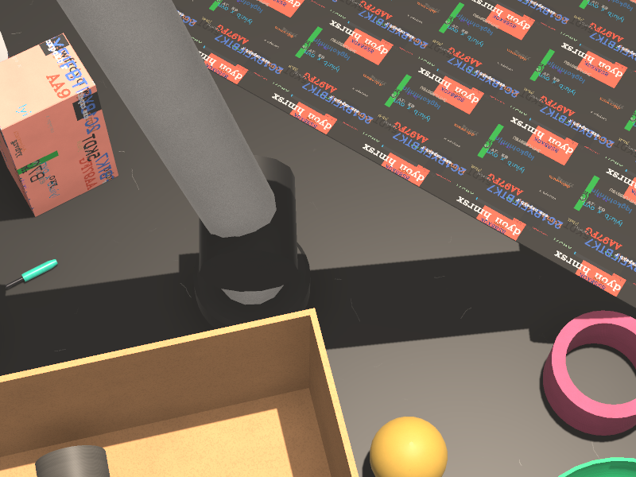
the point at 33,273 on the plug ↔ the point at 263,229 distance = 28 cm
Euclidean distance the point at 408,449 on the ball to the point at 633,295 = 105 cm
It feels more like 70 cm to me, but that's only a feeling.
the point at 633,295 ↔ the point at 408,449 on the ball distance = 105 cm
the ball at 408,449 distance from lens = 110 cm
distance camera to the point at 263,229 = 107 cm
